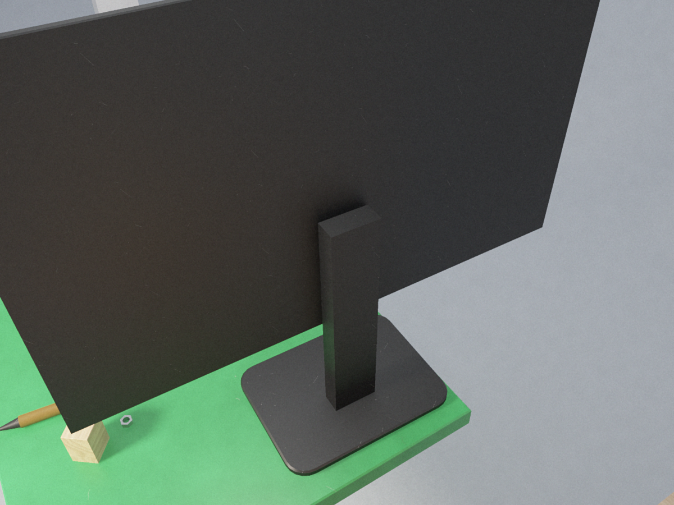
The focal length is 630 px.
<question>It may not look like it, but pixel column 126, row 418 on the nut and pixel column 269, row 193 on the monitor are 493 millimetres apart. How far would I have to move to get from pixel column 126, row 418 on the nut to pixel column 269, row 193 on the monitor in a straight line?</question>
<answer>493 millimetres</answer>
